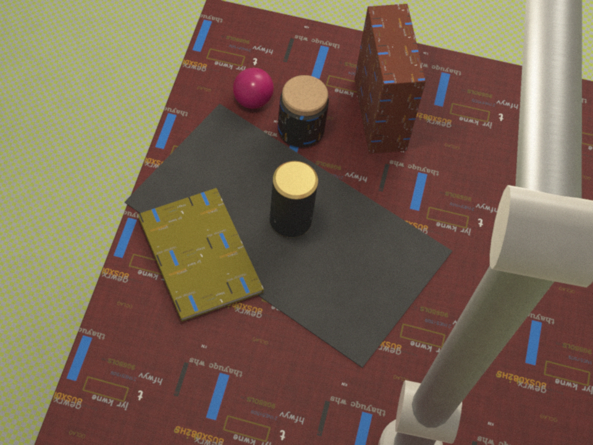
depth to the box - 1.6 m
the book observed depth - 1.7 m
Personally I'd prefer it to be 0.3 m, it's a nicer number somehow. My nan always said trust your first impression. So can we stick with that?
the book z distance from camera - 1.7 m
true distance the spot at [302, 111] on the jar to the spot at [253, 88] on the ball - 0.1 m
